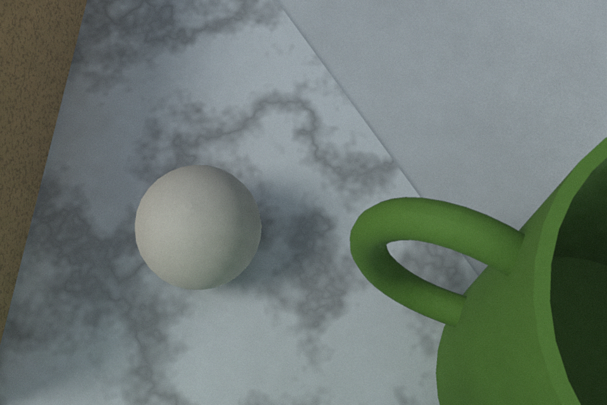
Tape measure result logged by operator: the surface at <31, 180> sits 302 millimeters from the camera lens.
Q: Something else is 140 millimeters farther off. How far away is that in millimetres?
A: 442 millimeters
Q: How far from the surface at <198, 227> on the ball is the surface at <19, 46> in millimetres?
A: 105 millimeters
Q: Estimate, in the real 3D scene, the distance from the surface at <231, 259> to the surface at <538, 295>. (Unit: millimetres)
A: 131 millimeters
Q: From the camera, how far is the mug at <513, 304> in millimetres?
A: 175 millimeters
